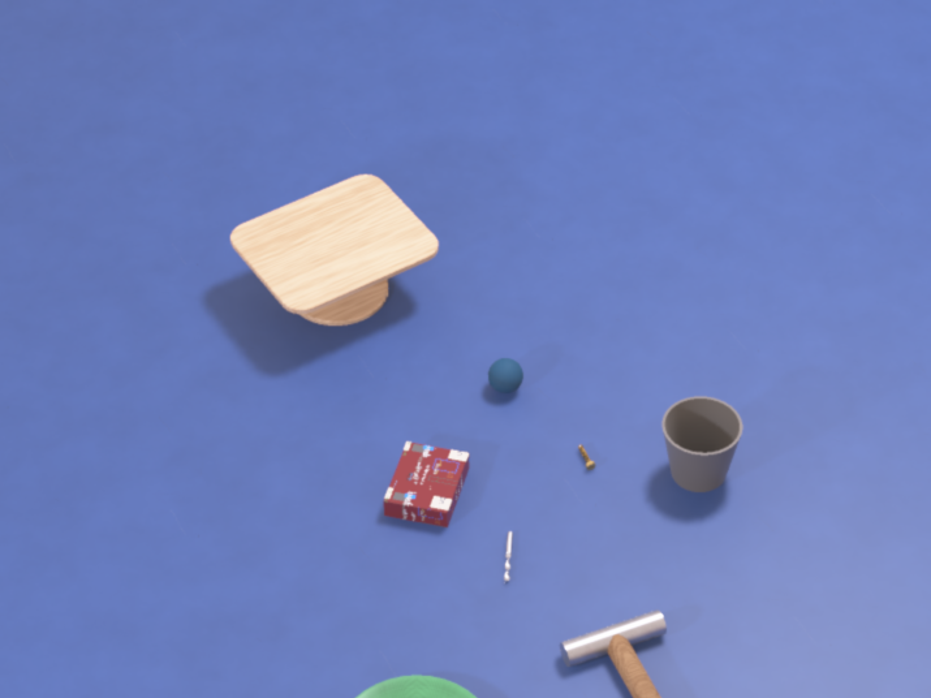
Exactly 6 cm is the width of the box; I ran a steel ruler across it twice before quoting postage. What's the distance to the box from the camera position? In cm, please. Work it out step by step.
True span ≈ 6.0 cm (from the question)
Edge pixels: (395, 472), (458, 496)
Span in pixels = √((458 - 395)² + (496 - 472)²) = 67 px
Focal length ≈ 2310 px
Distance from the camera = focal length × true span / span in pixels = 2310 × 6.0 / 67 = 206.9 cm
